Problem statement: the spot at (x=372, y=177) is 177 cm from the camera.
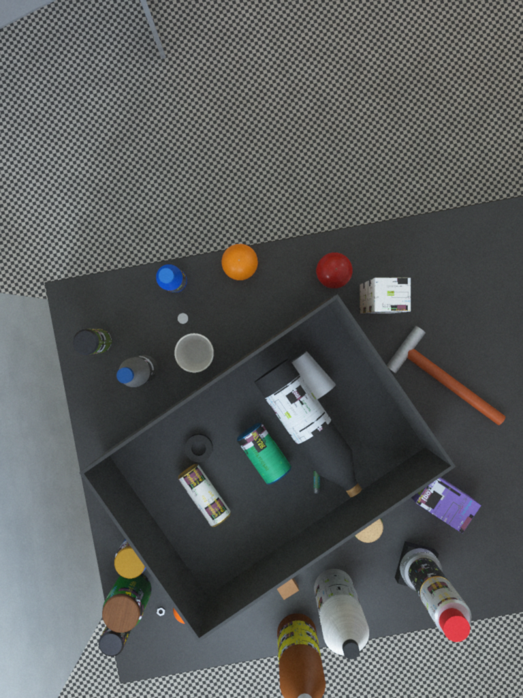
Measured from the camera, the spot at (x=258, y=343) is 124 cm away.
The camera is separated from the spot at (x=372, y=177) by 177 cm.
